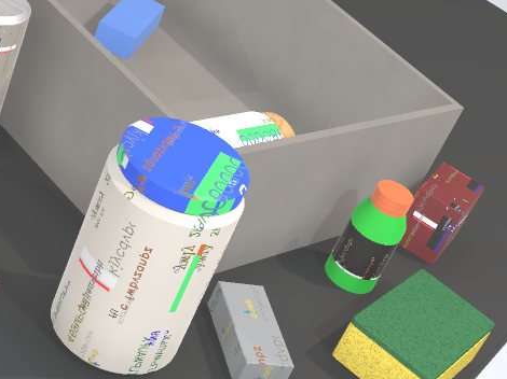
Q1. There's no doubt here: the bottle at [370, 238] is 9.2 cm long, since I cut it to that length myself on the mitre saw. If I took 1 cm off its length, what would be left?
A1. 8.2 cm

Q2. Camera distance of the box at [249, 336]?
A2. 78.8 cm

